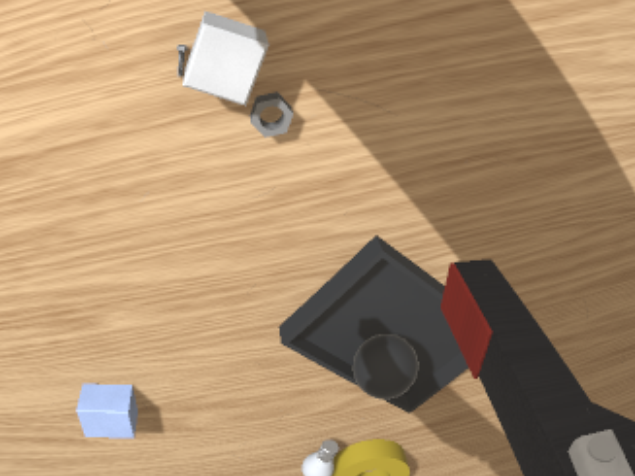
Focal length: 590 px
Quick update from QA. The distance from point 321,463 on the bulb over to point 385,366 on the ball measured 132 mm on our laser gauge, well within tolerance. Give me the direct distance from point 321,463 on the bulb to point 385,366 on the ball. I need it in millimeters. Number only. 132
